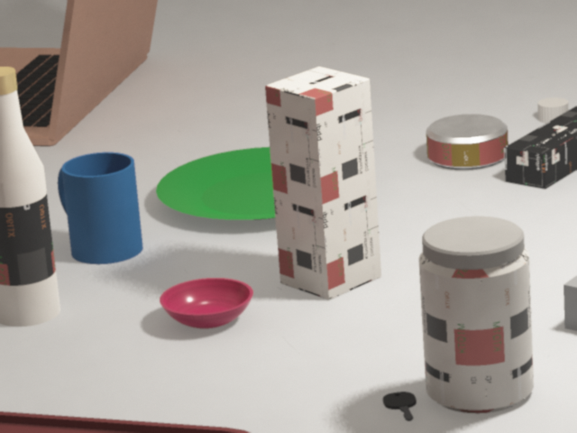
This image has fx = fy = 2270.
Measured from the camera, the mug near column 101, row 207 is 215 centimetres away.
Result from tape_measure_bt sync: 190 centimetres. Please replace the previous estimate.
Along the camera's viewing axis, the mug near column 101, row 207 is 190 centimetres out.
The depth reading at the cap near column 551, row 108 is 217 centimetres.
